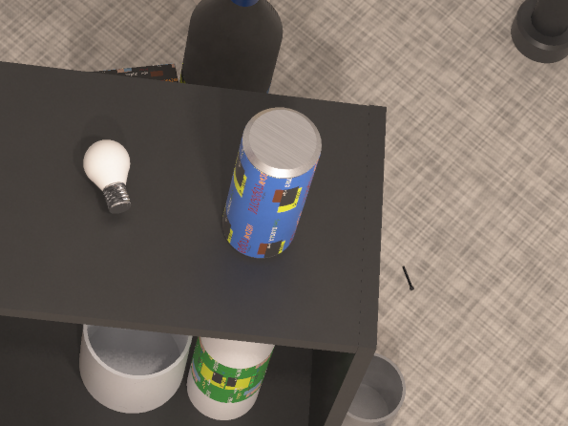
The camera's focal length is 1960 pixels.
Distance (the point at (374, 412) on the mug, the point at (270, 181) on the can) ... 0.68 m
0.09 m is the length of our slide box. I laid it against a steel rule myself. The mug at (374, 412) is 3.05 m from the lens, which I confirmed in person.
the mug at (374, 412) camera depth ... 3.05 m
